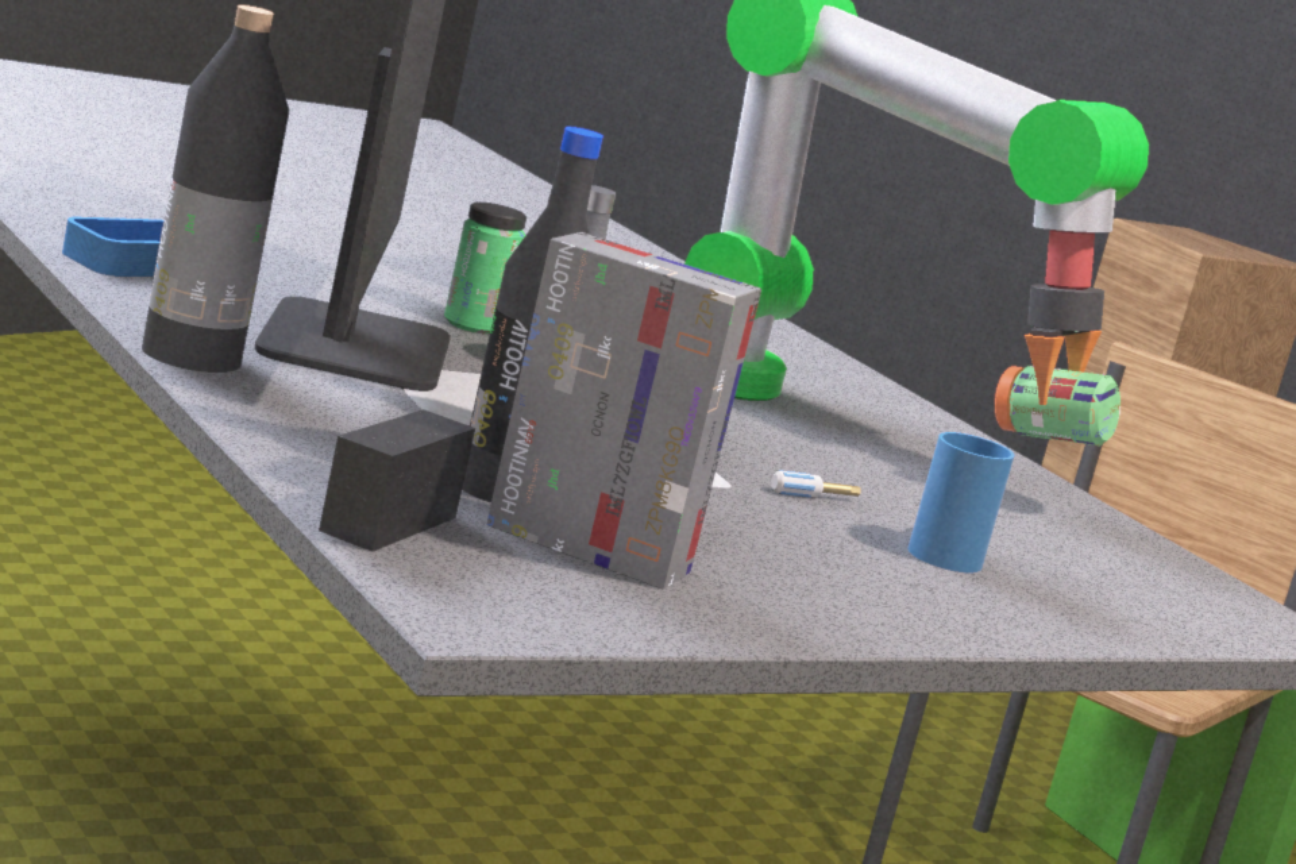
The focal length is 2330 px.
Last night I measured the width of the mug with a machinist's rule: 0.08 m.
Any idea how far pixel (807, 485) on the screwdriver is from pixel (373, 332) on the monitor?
0.58 m
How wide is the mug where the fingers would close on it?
0.08 m
